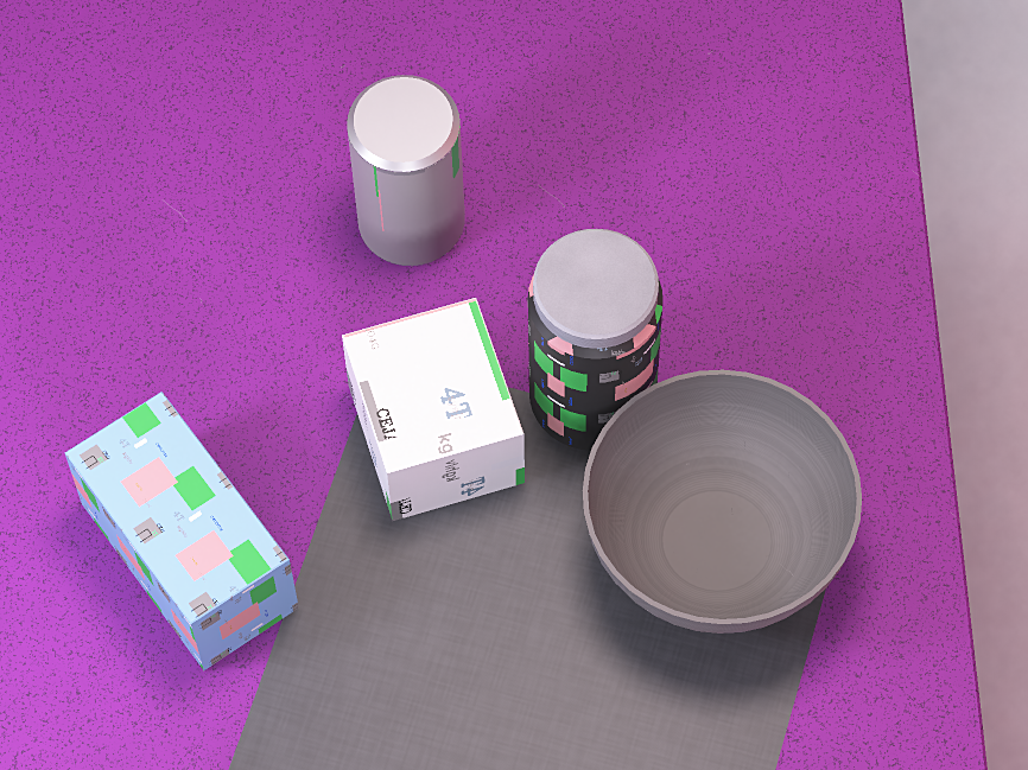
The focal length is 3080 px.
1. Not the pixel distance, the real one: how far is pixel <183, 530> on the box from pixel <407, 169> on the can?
0.25 m
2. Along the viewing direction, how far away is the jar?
1.71 m
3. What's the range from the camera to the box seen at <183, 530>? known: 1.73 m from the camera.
1.73 m
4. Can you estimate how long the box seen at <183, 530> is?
0.15 m
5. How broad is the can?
0.06 m
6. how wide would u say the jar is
0.07 m
